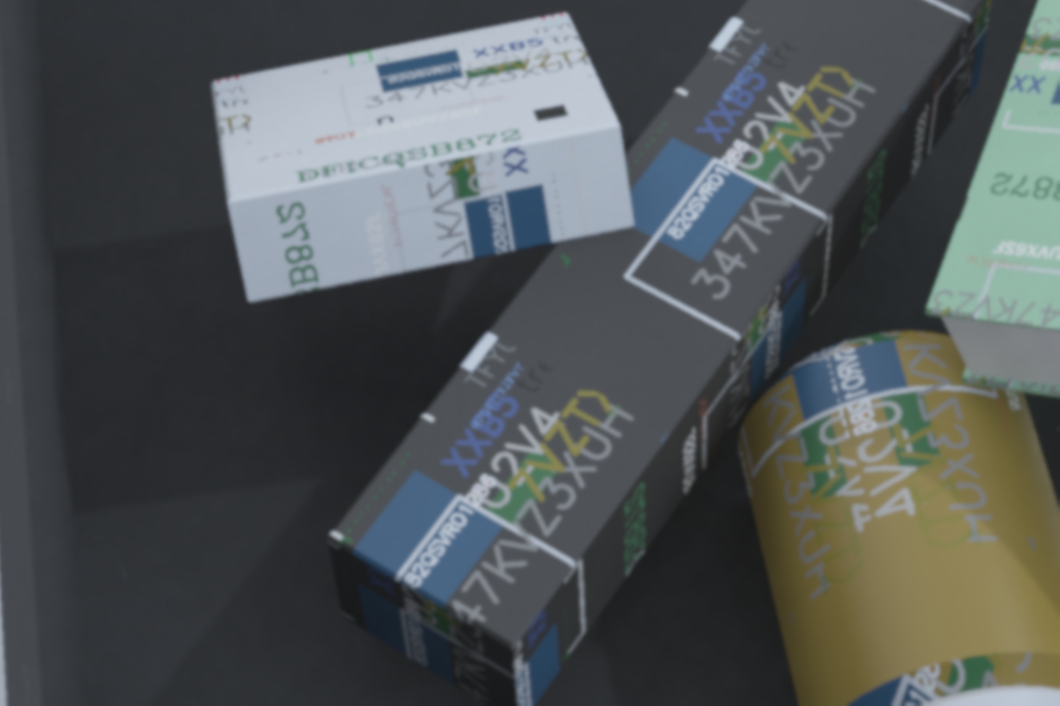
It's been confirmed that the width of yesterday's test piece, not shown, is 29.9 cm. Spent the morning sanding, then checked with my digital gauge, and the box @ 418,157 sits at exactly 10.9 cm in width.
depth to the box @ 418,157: 81 cm
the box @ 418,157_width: 10.9 cm
